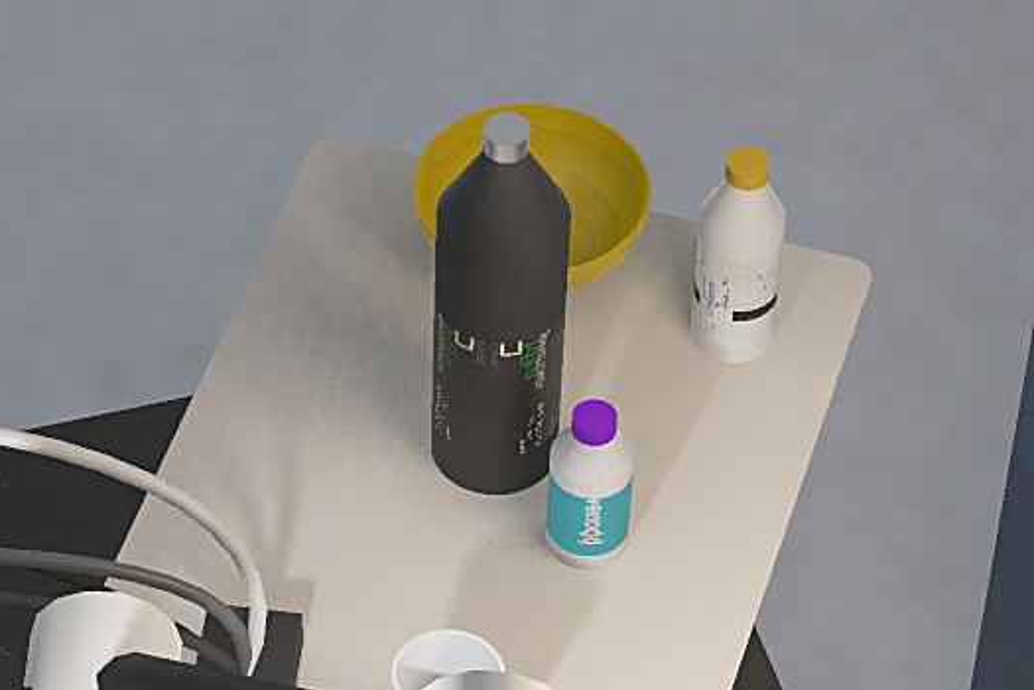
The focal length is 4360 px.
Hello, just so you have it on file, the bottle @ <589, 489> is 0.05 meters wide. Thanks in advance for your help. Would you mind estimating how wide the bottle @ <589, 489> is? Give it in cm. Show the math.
Actual size = 5.0 cm (given)
Answer: 5.0 cm
